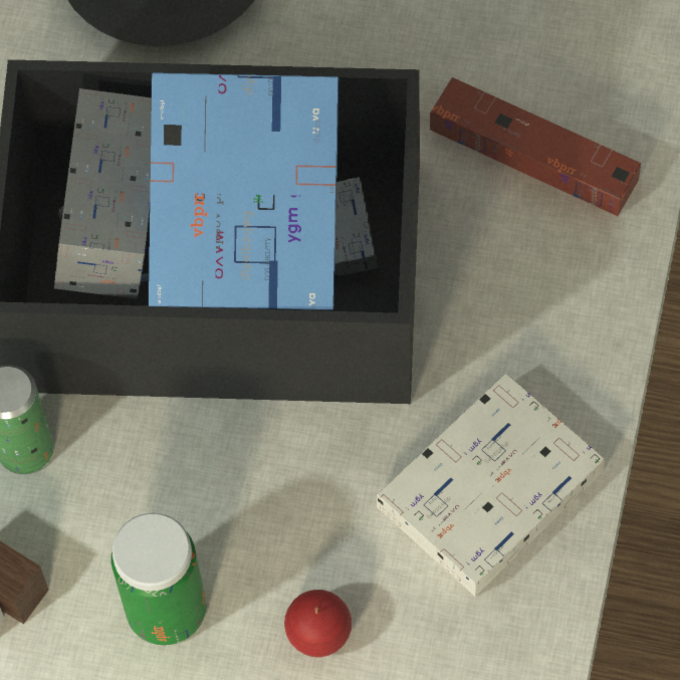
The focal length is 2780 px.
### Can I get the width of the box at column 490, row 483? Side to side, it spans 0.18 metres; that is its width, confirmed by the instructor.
0.18 metres

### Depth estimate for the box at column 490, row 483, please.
2.58 metres

